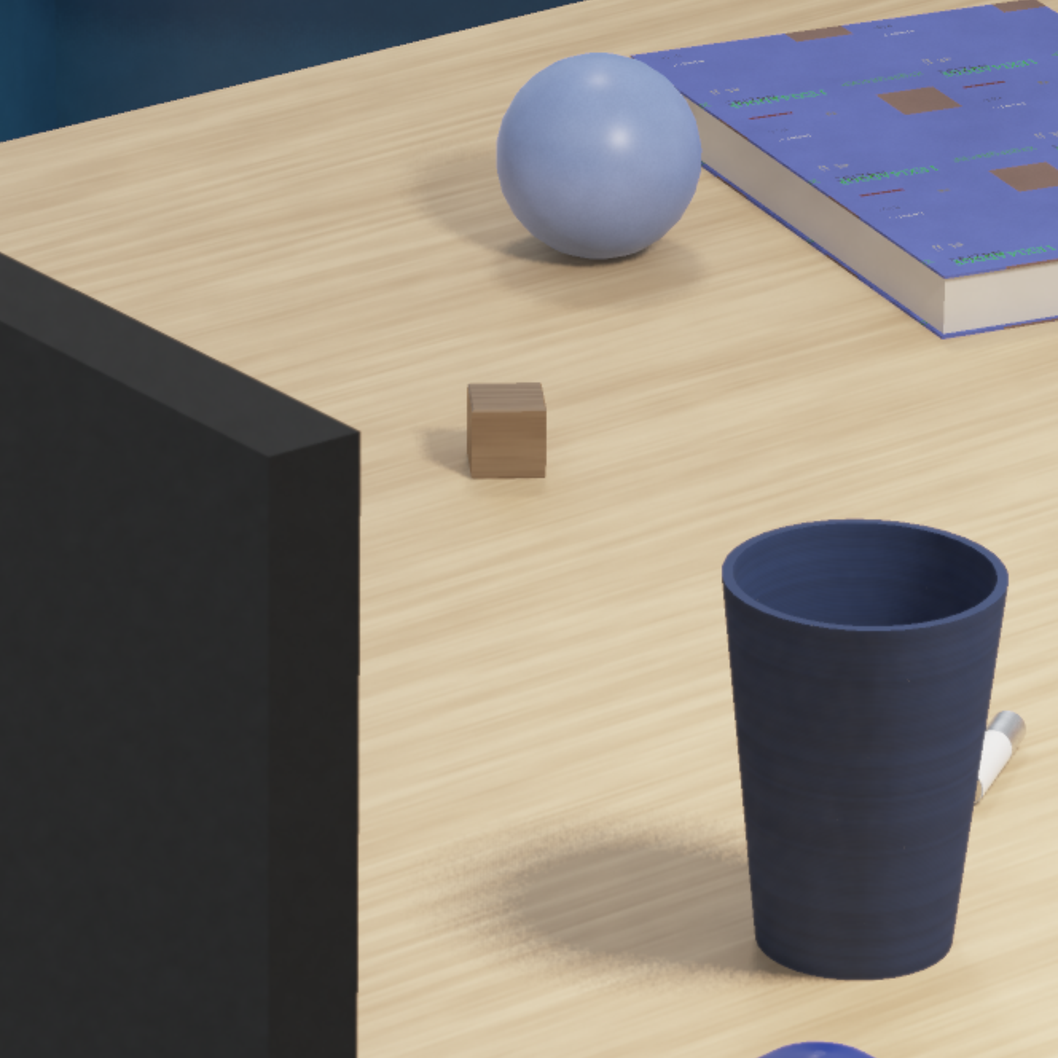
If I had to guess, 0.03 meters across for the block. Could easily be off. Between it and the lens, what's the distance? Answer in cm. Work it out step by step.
True size ≈ 2.4 cm
Edges: (467, 431), (545, 431)
Size in the image = 545 - 467 = 78 px
Focal length ≈ 8030 px
Depth = focal length · true size / size in the image = 8030 · 2.4 / 78 = 247.1 cm
